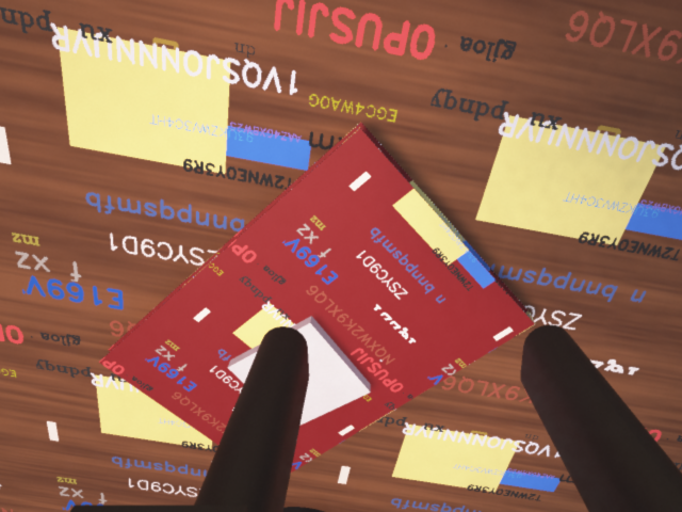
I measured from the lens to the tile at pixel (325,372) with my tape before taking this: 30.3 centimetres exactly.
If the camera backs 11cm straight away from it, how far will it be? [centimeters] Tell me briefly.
It works out to 41.3cm.

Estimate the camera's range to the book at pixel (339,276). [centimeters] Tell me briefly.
The depth is 27.7cm.

